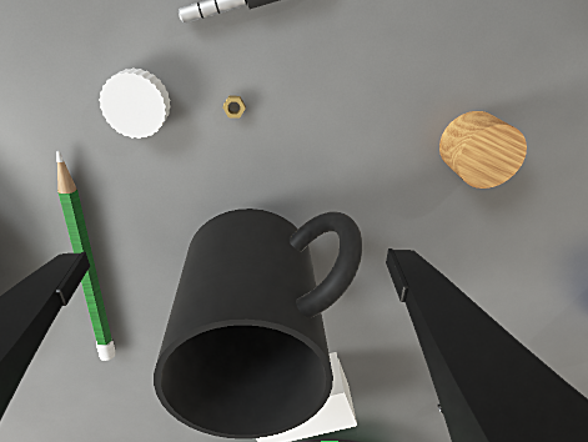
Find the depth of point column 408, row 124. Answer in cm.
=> 21.5
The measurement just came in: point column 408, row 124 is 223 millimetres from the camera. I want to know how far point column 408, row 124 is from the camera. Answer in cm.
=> 22.3
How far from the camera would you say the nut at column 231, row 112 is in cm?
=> 20.9
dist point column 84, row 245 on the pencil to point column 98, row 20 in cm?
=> 12.2
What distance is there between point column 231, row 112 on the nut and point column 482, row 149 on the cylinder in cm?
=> 12.6
